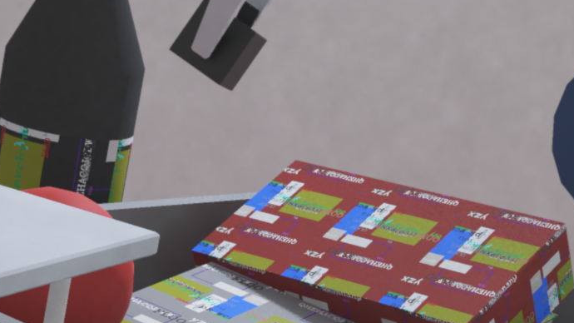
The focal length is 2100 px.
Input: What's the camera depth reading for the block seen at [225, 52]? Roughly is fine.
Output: The block seen at [225, 52] sits about 159 cm away.
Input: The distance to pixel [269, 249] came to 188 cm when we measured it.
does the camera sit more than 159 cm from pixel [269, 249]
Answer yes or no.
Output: Yes.
